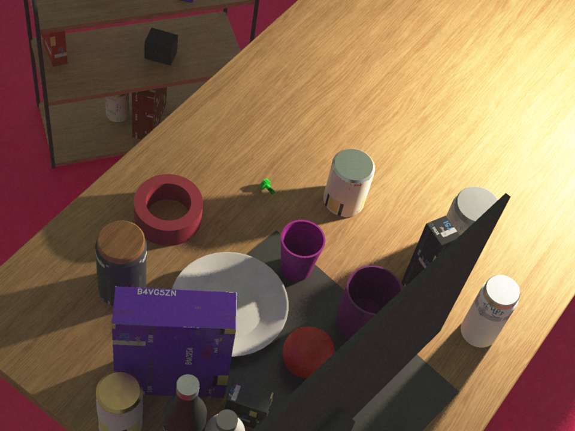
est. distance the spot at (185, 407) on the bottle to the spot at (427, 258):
48.2 cm
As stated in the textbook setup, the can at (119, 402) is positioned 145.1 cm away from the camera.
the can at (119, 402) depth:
145.1 cm
